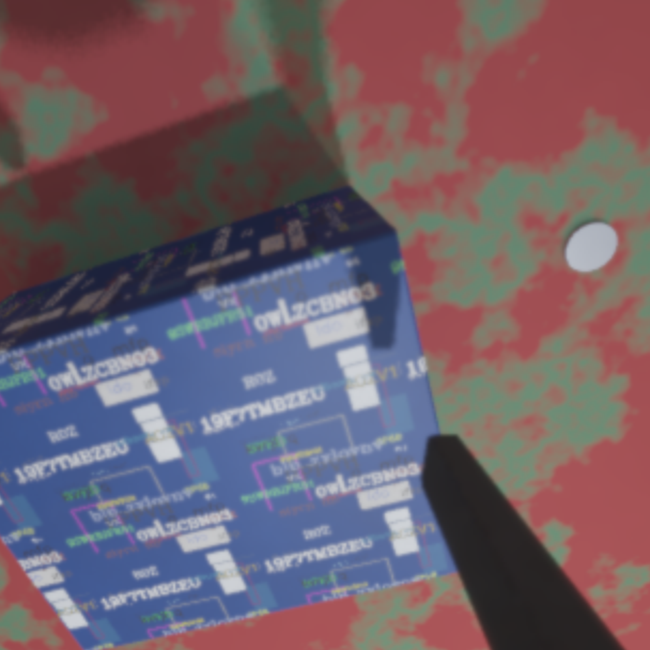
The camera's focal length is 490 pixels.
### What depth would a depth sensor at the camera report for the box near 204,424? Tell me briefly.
12.7 cm, roughly.

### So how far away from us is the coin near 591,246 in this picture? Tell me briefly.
That's 19.3 cm.

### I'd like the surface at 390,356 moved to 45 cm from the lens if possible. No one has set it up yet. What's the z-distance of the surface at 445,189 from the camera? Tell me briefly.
That's 17.9 cm.

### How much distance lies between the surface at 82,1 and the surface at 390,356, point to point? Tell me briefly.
They're about 14.1 cm apart.

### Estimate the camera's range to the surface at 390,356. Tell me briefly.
That's 12.5 cm.

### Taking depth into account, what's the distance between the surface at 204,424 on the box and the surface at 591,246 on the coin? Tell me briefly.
About 15.4 cm, straight-line.

